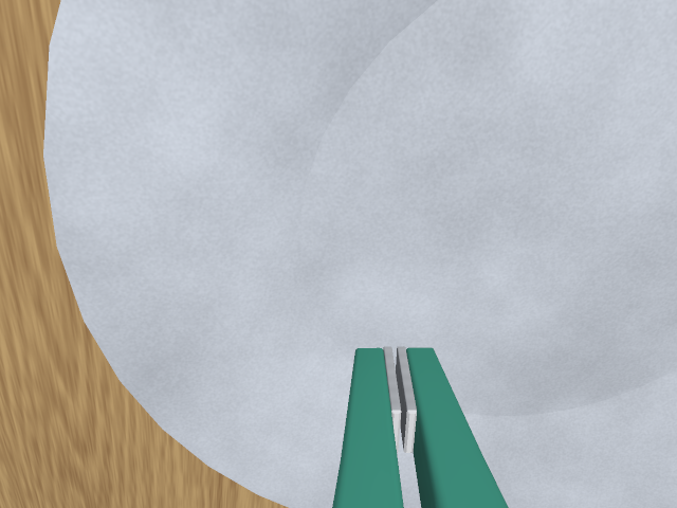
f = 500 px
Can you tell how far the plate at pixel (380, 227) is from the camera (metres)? 0.114
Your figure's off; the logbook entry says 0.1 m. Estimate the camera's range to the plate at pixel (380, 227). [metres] 0.1
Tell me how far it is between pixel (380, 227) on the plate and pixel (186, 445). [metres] 0.069
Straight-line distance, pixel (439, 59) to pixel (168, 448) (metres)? 0.124
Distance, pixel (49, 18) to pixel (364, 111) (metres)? 0.053
